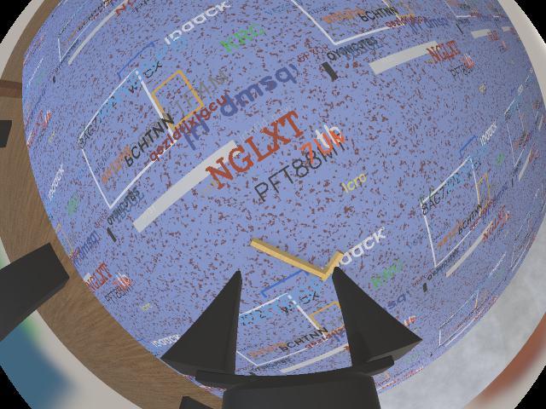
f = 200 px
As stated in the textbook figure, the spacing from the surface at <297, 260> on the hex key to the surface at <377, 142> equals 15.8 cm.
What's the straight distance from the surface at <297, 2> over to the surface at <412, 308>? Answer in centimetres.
48.4 cm.
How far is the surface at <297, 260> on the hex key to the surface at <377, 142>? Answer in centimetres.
15.8 cm.
